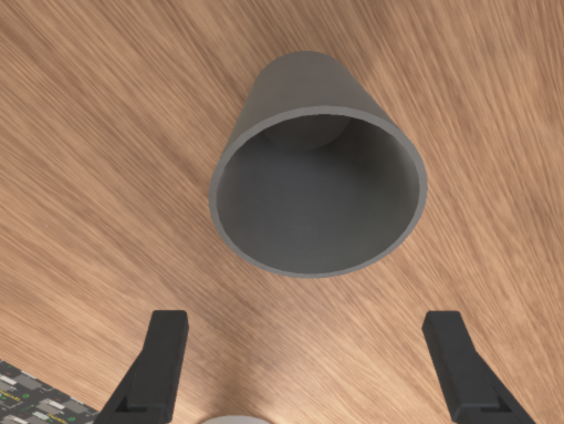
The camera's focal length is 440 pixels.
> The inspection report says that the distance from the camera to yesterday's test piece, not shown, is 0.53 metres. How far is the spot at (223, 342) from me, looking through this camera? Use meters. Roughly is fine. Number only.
0.38
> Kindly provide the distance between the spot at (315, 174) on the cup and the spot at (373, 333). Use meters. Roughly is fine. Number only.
0.19
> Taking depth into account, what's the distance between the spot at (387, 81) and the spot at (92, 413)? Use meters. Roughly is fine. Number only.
2.46
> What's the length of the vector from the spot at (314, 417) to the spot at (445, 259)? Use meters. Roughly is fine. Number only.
0.25
